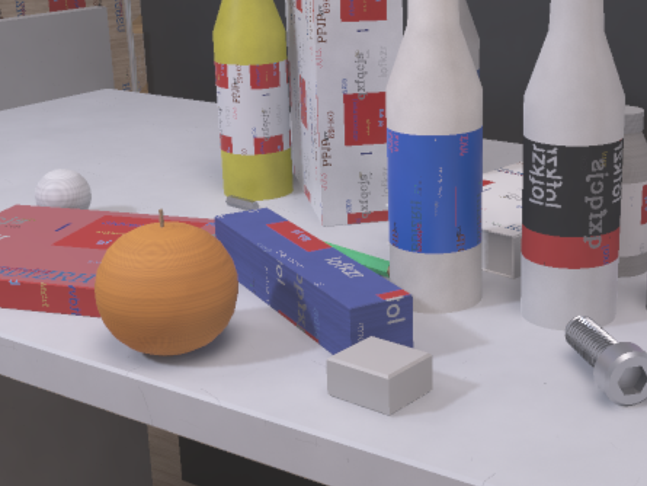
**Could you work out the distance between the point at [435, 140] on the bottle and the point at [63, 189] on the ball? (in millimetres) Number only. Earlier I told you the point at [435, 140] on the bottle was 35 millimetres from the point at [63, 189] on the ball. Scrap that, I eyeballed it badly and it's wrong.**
354

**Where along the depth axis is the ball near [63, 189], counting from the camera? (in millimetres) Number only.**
921

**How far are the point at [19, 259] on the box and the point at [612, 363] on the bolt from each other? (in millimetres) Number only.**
415

